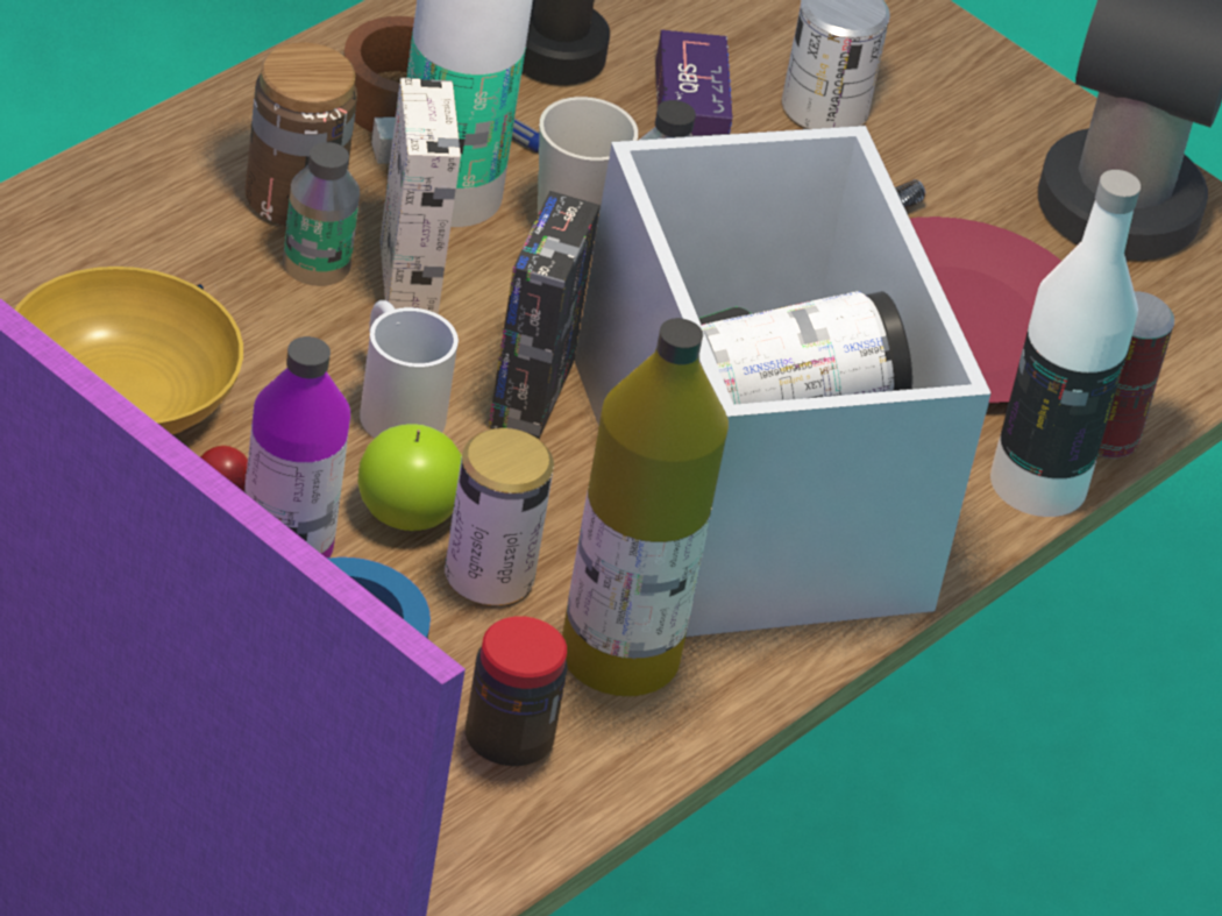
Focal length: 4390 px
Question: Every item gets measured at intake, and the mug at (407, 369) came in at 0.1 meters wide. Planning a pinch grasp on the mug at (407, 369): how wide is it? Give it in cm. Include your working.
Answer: Physical span = 10.0 cm, as given
No estimate is needed, so the answer is 10.0 cm.
